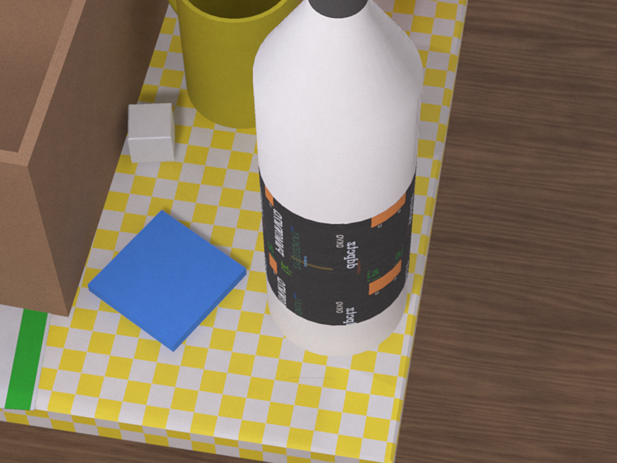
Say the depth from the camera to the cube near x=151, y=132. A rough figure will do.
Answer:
112 centimetres
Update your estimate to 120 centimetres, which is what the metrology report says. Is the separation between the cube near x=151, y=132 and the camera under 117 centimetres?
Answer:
no
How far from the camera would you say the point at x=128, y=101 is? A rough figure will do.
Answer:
122 centimetres
